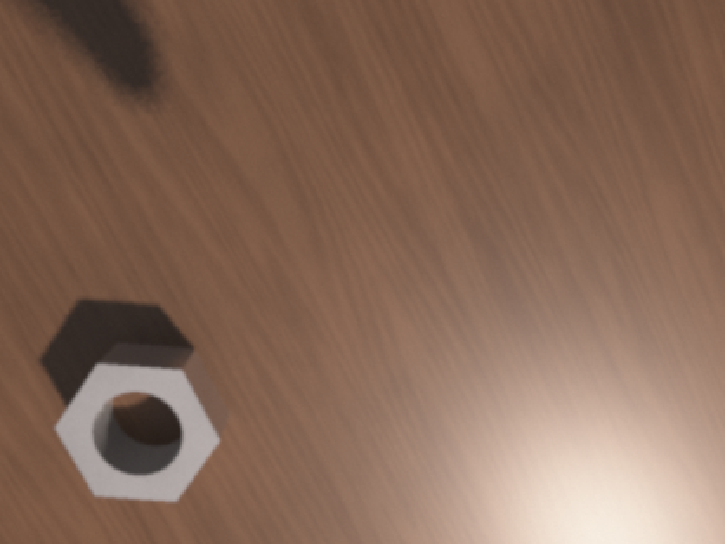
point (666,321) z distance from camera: 24 centimetres.
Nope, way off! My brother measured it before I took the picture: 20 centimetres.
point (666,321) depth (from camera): 20 centimetres.
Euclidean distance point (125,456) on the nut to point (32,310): 4 centimetres.
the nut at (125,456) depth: 19 centimetres.
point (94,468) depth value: 19 centimetres.
